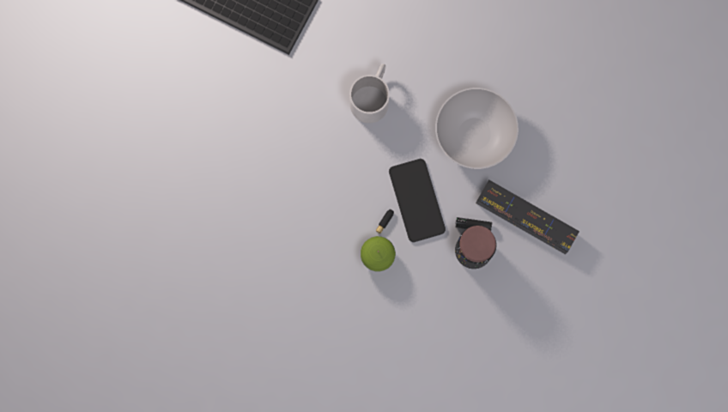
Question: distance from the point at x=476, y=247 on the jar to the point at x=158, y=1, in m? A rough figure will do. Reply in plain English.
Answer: About 0.8 meters.

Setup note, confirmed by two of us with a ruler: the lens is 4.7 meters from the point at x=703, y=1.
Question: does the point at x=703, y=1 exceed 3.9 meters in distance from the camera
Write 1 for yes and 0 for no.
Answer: 1

